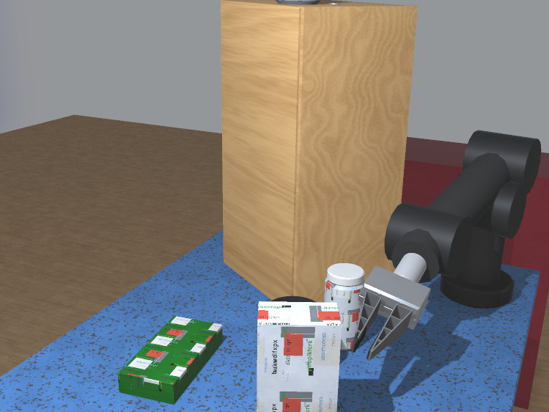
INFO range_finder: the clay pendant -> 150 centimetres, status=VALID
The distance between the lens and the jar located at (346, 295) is 102.7 centimetres.
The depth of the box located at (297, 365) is 81.4 centimetres.
